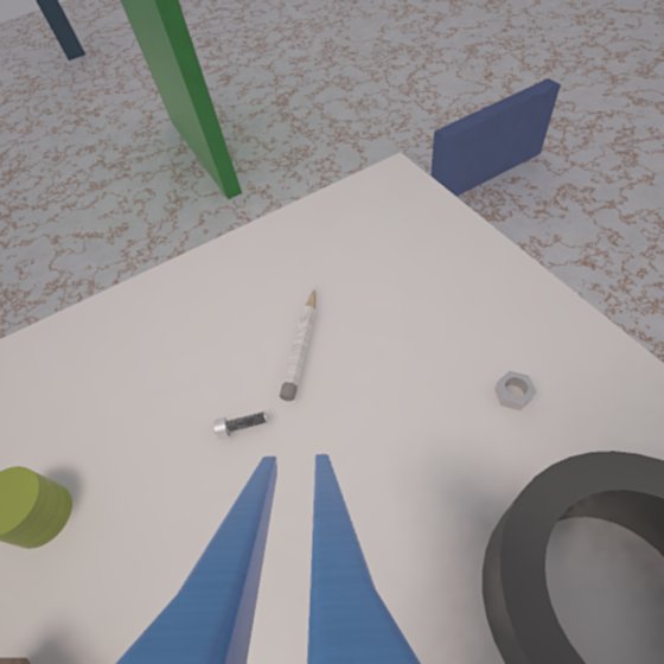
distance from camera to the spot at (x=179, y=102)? The spot at (x=179, y=102) is at a depth of 1787 millimetres.
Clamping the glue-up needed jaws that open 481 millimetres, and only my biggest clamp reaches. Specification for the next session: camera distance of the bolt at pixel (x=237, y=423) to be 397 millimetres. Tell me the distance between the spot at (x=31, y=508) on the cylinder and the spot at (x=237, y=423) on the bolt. The spot at (x=31, y=508) on the cylinder and the spot at (x=237, y=423) on the bolt are 112 millimetres apart.
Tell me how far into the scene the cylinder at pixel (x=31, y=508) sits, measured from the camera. The range from the camera to the cylinder at pixel (x=31, y=508) is 239 millimetres.
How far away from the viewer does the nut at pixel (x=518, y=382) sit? The nut at pixel (x=518, y=382) has a depth from the camera of 277 millimetres.
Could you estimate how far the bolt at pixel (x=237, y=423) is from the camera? The z-distance from the camera to the bolt at pixel (x=237, y=423) is 278 millimetres.
